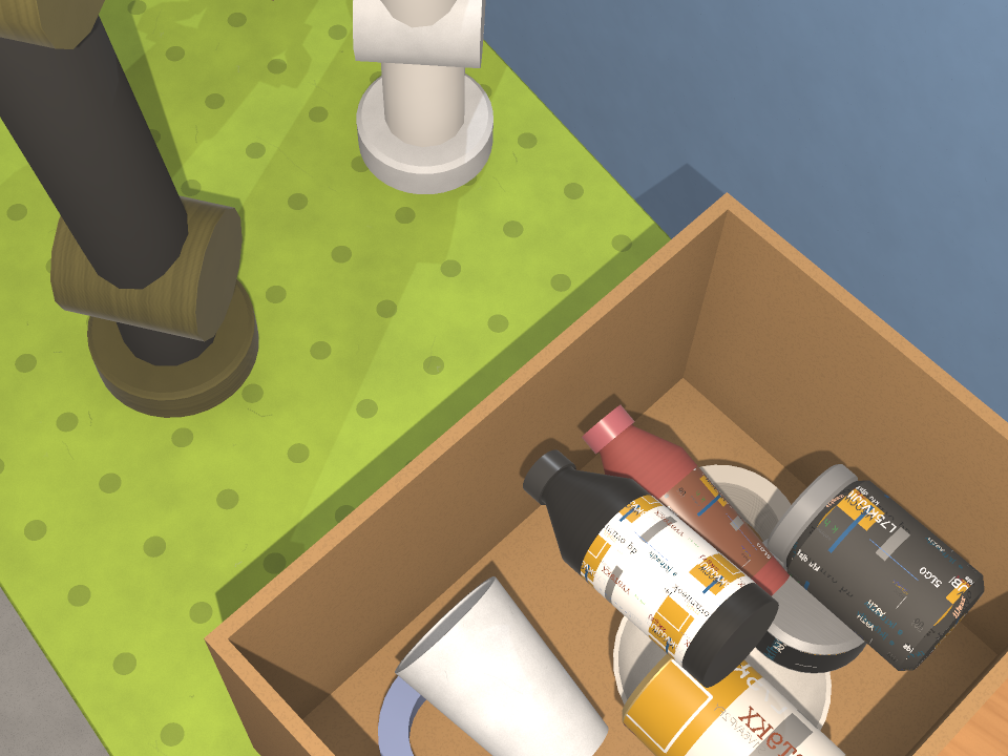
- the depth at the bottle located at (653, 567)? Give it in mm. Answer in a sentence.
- I'd say 846 millimetres.
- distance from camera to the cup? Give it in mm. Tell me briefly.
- Approximately 923 millimetres.
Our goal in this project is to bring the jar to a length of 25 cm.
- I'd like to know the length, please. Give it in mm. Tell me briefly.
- around 111 millimetres
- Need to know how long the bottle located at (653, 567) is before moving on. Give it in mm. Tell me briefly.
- Roughly 157 millimetres at its longest.
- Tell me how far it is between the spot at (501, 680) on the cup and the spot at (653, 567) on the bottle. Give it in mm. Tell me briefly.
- Just about 134 millimetres.
